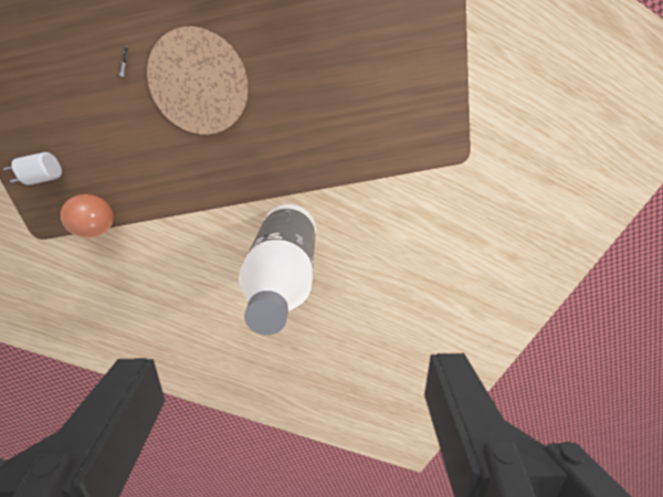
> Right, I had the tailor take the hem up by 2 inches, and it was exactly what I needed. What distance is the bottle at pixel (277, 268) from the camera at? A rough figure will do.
around 11 inches
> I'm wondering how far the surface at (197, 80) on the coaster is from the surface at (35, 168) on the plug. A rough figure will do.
around 7 inches
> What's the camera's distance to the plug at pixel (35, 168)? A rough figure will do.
around 14 inches
